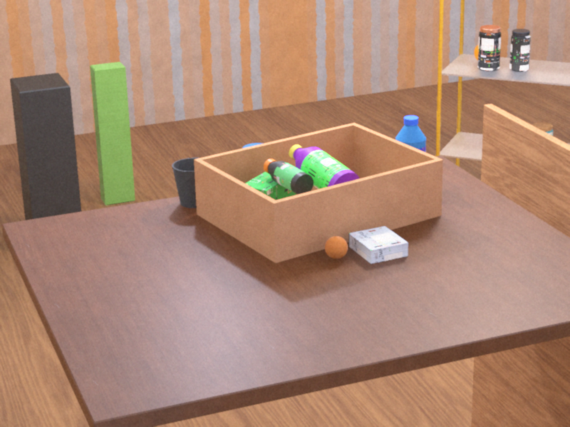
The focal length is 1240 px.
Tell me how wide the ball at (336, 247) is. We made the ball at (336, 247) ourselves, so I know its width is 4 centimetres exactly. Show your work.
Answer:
True size ≈ 4.0 cm (given)
So the width is 4.0 cm.
